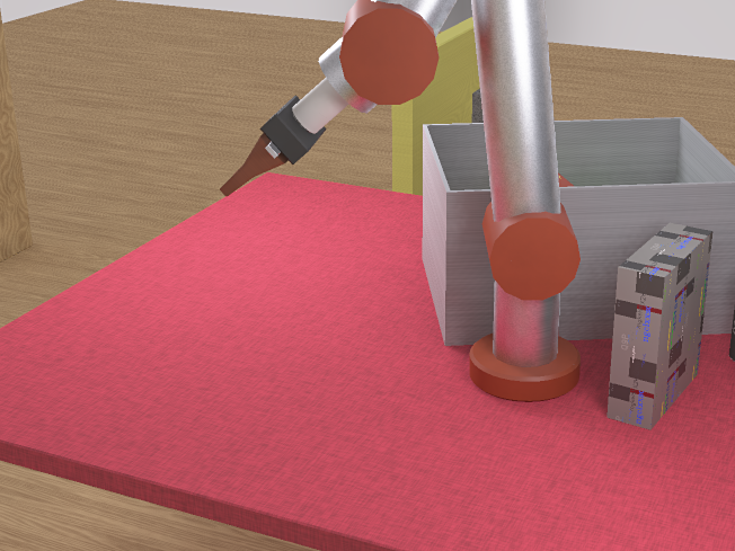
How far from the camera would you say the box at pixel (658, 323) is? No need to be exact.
~1.4 meters
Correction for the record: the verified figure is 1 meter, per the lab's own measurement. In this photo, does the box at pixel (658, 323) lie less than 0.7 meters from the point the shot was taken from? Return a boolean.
false
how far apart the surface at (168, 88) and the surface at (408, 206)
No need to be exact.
~2.7 meters
